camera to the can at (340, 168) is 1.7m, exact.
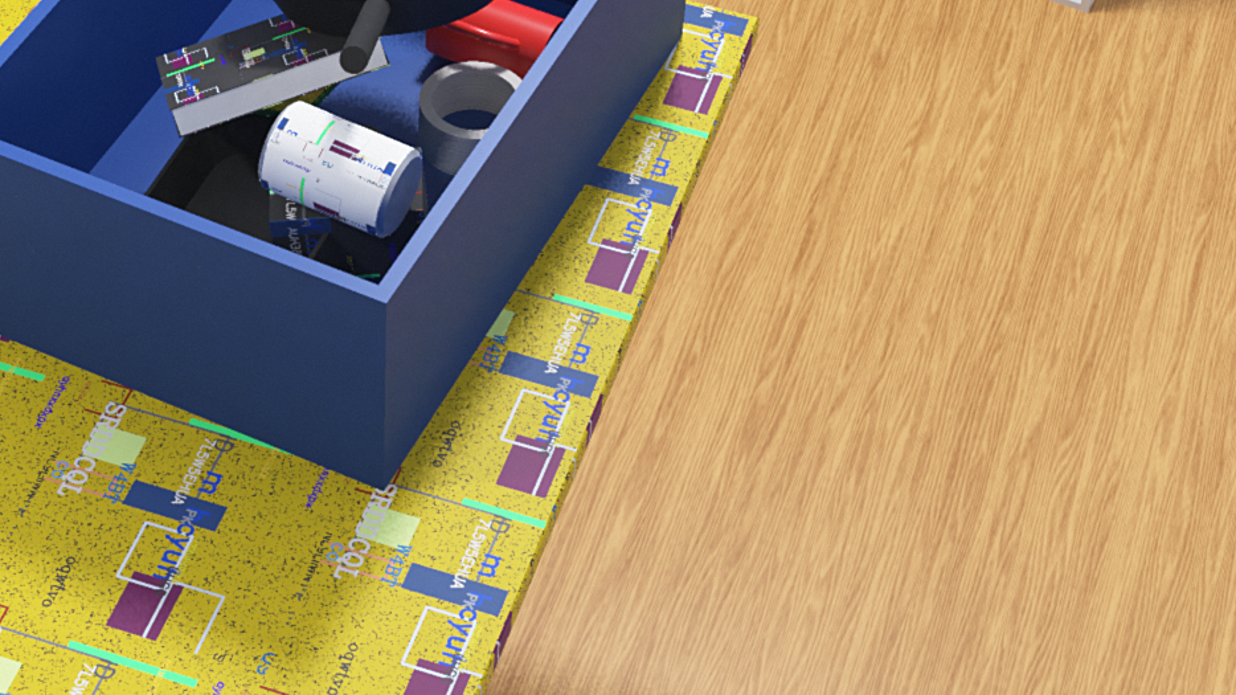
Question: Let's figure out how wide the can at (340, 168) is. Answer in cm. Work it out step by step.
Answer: Depth = 170.0 cm (your figure)
Edges: (321, 211), (358, 126)
Size in pixels = √((358 - 321)² + (211 - 126)²) = 93 px
Focal length ≈ 2960 px
Physical size = depth · size in pixels / focal length = 170.0 · 93 / 2960 = 5.3 cm
